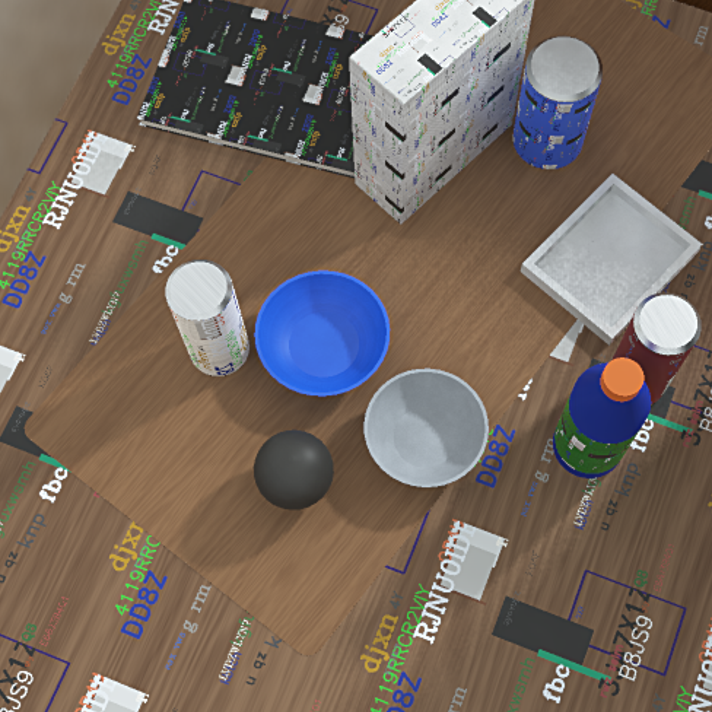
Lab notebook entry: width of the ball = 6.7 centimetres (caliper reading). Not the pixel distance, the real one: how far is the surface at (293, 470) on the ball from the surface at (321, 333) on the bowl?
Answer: 16.5 centimetres
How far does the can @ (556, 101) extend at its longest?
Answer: 13.2 centimetres
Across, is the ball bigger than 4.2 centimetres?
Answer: Yep
